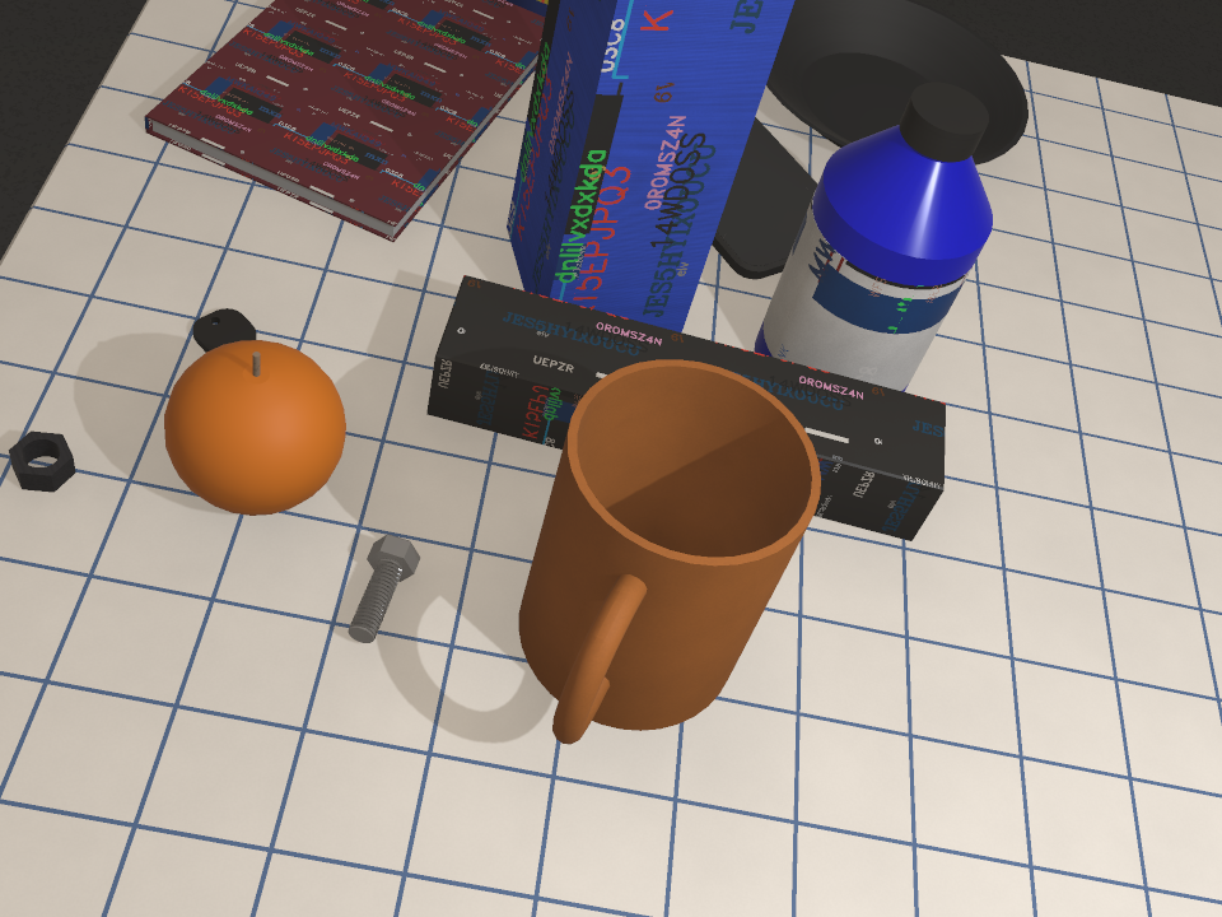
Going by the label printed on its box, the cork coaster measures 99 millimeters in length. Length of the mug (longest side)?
~131 millimeters.
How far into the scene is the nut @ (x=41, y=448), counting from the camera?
~515 millimeters.
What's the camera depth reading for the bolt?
~499 millimeters.
